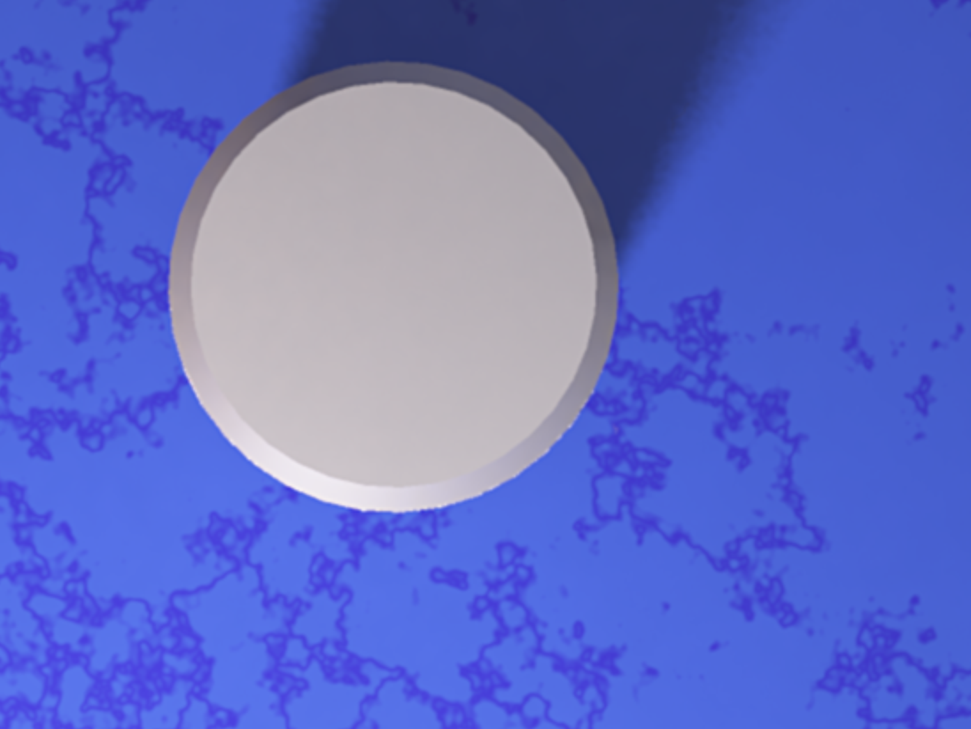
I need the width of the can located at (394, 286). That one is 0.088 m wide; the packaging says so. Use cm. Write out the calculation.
Real size ≈ 8.8 cm (as stated)
Answer: 8.8 cm
